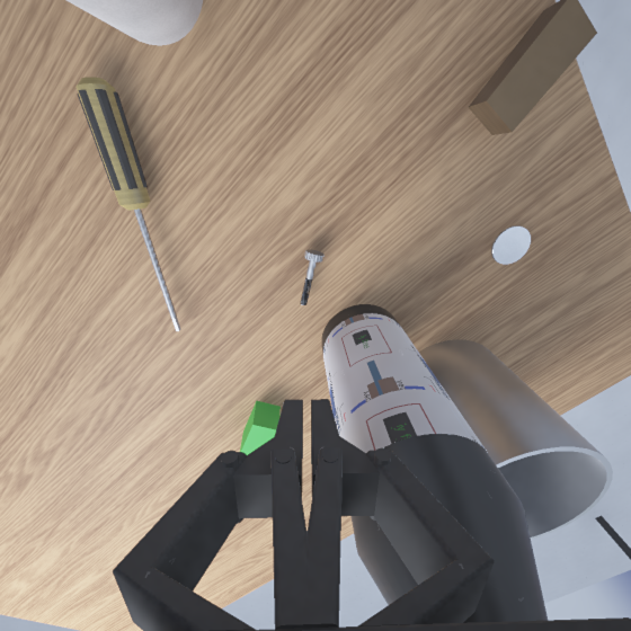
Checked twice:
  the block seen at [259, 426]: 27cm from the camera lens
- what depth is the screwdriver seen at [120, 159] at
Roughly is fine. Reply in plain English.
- It's 17cm away.
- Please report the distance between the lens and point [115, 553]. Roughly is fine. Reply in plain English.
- The camera is 41cm from point [115, 553].
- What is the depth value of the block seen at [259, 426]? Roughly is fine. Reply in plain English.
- That's given as 27cm.
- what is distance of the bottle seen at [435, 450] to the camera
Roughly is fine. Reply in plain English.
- 12cm.
